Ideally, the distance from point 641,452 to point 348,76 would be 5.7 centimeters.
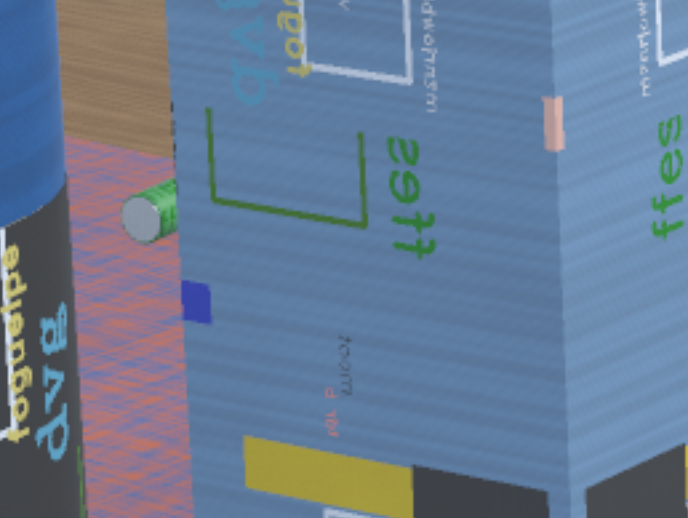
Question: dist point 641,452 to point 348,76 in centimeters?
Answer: roughly 6.9 centimeters

